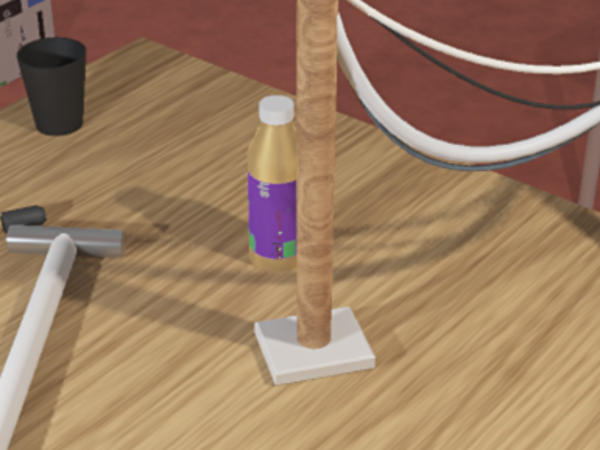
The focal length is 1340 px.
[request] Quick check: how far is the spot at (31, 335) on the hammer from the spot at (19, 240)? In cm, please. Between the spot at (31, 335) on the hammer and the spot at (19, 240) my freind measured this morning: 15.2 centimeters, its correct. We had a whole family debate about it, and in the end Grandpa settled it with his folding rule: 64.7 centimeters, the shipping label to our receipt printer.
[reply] 15.2 cm
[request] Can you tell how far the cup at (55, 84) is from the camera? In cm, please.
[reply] about 141.7 cm
